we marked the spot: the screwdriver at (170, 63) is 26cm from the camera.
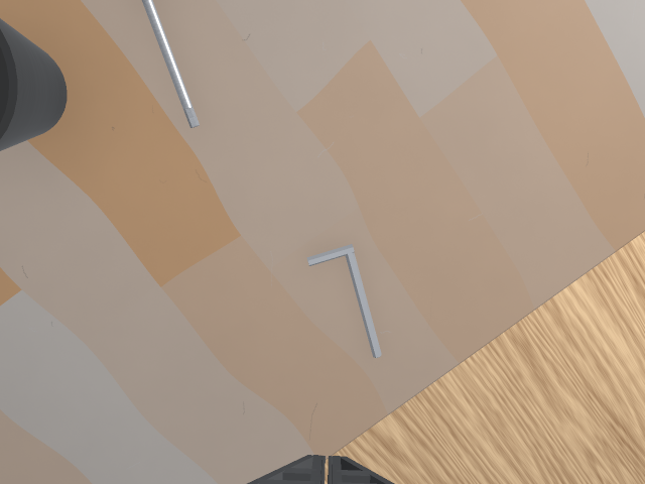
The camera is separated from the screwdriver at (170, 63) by 26cm.
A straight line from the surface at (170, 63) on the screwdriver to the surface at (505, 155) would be 18.7cm long.
